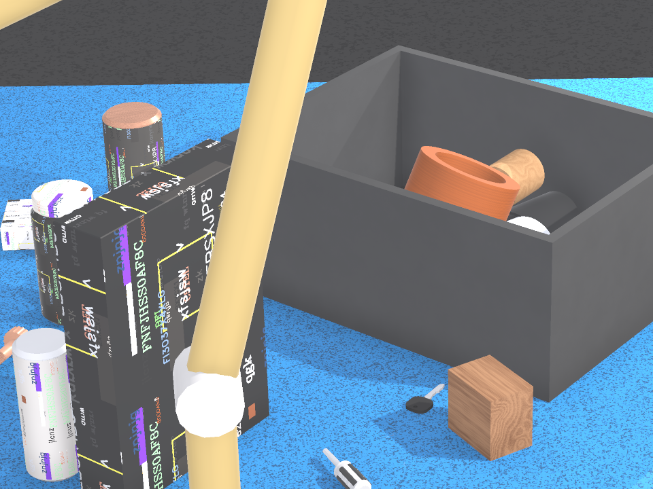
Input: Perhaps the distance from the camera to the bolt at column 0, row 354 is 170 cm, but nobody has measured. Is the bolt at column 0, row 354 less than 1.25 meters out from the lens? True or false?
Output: false
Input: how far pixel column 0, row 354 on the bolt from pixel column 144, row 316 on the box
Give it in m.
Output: 0.32 meters
